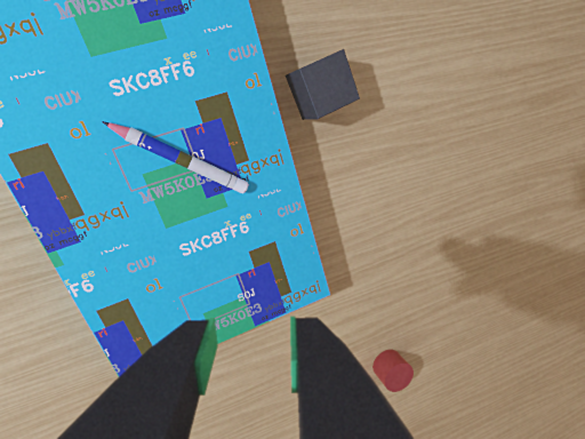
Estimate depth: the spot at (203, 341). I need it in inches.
Around 3.3 inches
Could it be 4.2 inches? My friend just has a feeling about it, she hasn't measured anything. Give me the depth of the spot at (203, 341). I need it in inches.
Around 3.3 inches
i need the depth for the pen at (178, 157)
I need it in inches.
Around 8.3 inches
